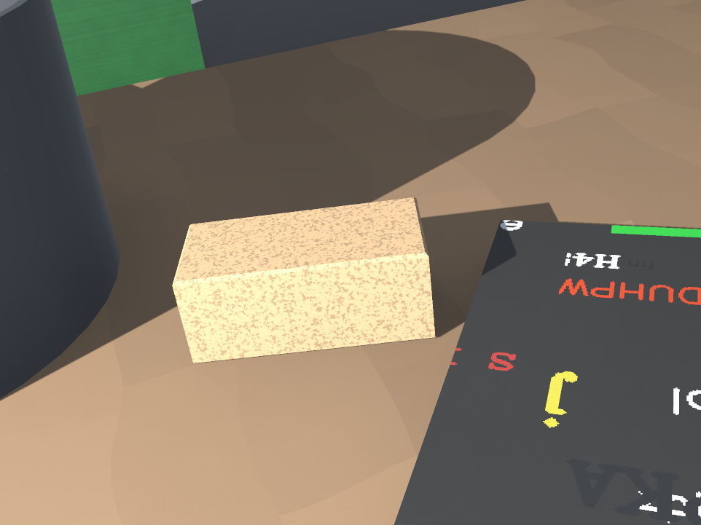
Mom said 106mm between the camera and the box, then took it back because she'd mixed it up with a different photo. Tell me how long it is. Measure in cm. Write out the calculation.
Distance ≈ 22.0 cm
Edge pixels: (175, 295), (429, 267)
Size in pixels = √((429 - 175)² + (295 - 267)²) = 256 px
Focal length ≈ 840 px
Physical size = distance · size in pixels / focal length = 22.0 · 256 / 840 = 6.7 cm
